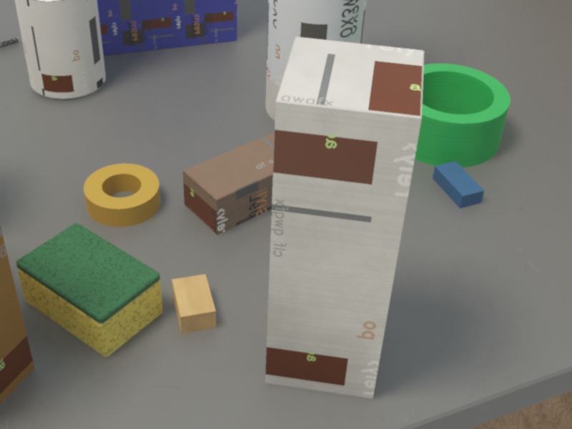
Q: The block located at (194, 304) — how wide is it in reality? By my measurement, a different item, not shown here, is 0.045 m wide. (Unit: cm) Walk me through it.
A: Distance from the camera ≈ 57.2 cm
Edge pixels: (175, 307), (211, 299)
Span in pixels = √((211 − 175)² + (307 − 299)²) = 37 px
Focal length ≈ 820 px
Real span = distance from the camera × span in pixels / focal length = 57.2 × 37 / 820 = 2.6 cm
